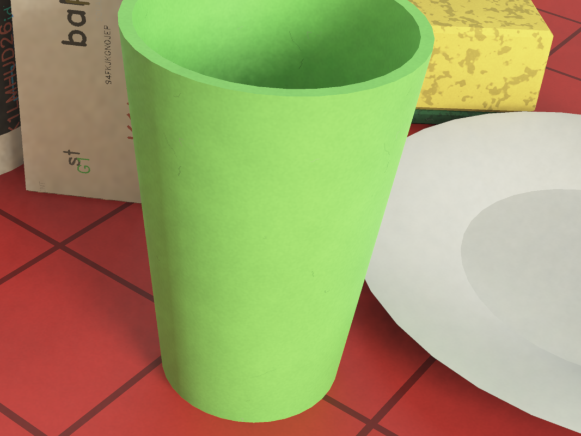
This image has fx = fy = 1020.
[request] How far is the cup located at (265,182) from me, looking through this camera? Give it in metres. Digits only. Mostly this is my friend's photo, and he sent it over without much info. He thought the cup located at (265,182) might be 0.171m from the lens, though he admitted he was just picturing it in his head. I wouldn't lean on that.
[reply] 0.208
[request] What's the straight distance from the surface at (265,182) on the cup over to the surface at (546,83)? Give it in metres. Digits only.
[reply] 0.256
